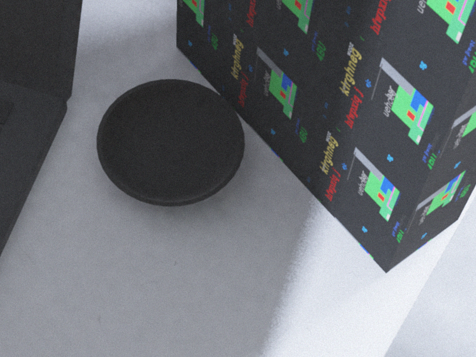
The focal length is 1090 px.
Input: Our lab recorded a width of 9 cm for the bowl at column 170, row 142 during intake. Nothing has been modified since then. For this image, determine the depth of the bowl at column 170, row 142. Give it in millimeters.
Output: About 681 mm.
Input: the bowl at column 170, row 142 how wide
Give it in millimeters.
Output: 90 mm.
